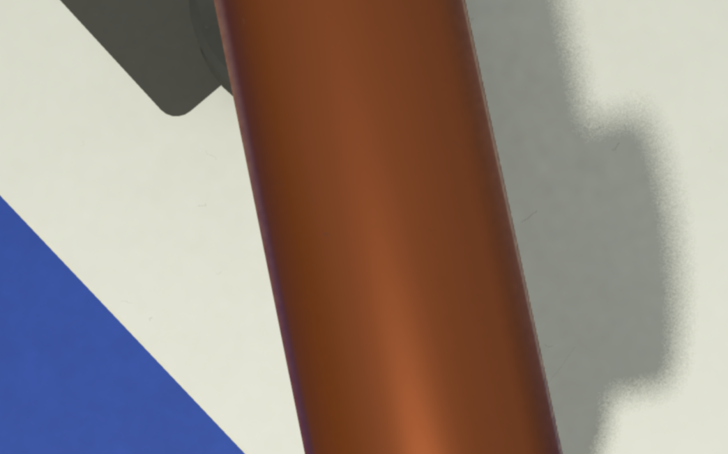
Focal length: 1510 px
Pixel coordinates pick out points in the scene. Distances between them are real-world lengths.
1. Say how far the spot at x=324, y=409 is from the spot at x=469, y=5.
around 18.4 inches
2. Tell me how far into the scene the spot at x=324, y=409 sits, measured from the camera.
around 17.5 inches
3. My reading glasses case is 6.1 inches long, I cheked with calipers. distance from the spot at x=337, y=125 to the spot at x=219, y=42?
around 15.9 inches
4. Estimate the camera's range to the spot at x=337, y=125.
around 17.2 inches
